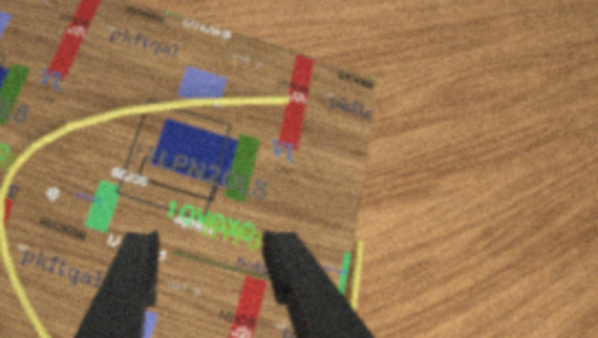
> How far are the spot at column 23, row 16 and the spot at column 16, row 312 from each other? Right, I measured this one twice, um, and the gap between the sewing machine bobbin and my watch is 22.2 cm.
21.6 cm.
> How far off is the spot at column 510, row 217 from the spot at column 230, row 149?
24.4 cm.
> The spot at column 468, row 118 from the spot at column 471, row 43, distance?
8.1 cm.
